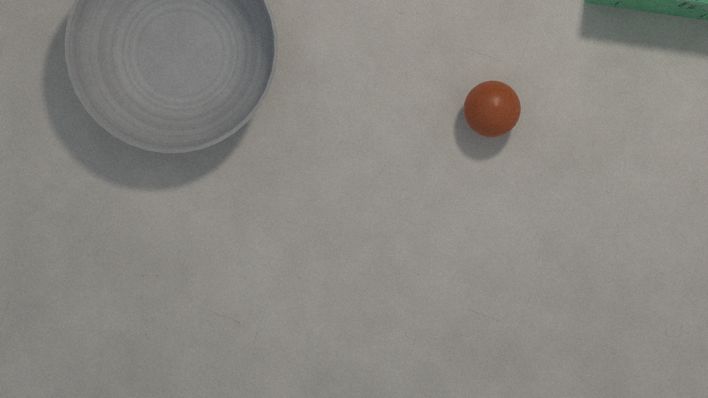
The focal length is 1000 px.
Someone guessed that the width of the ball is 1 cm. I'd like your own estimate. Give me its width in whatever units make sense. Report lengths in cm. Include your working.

Depth ≈ 81.1 cm
Edge pixels: (468, 124), (515, 93)
Span in the image = √((515 - 468)² + (124 - 93)²) = 56 px
Physical span = depth · span in the image / focal length = 81.1 · 56 / 1000 = 4.5 cm
